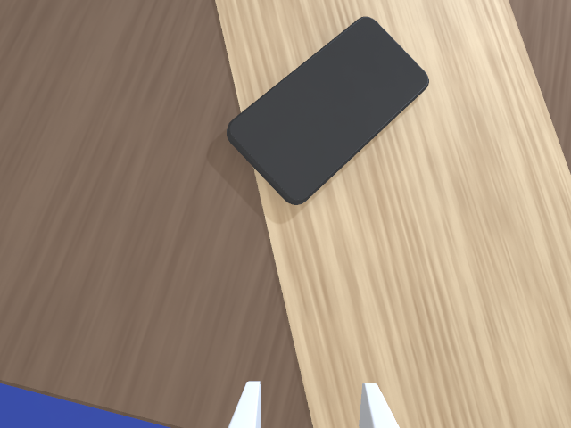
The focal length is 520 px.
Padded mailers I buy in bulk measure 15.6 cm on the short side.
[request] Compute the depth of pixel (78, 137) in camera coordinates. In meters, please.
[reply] 0.335m
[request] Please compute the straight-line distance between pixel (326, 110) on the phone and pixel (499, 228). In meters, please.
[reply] 0.155m
